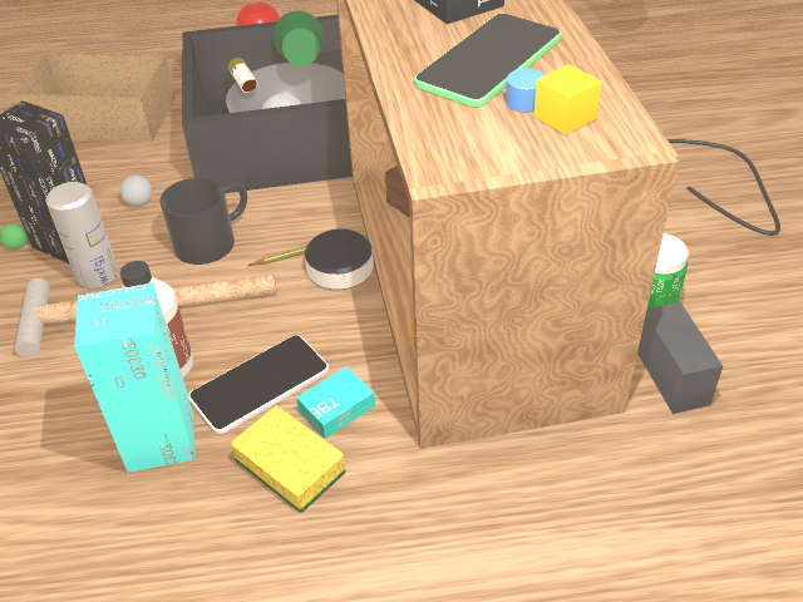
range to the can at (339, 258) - 111.6 centimeters.
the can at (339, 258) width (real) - 8.1 centimeters.
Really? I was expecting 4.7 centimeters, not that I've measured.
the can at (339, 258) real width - 8.1 centimeters.
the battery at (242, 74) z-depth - 132.6 centimeters.
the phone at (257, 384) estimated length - 14.8 centimeters.
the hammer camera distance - 108.5 centimeters.
